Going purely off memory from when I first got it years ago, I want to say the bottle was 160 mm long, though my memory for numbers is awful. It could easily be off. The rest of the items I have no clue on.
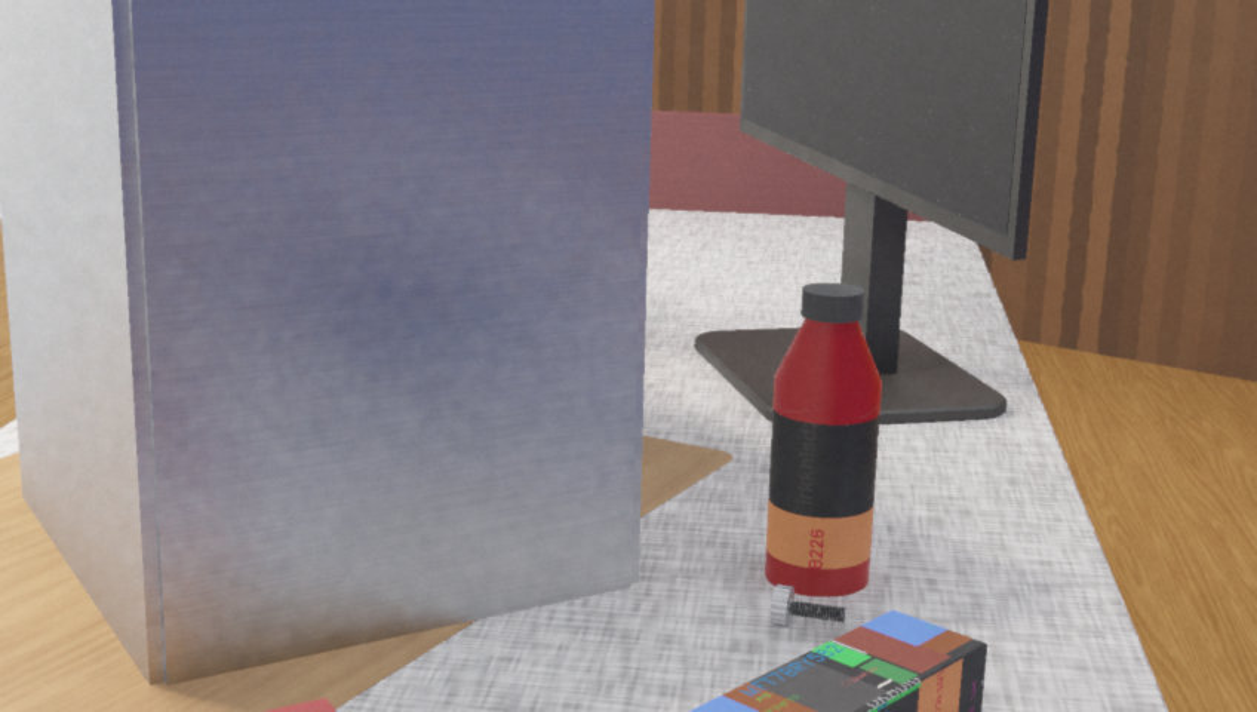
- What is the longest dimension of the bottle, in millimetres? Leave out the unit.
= 153
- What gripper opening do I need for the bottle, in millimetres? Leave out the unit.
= 51
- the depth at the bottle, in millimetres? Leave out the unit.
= 804
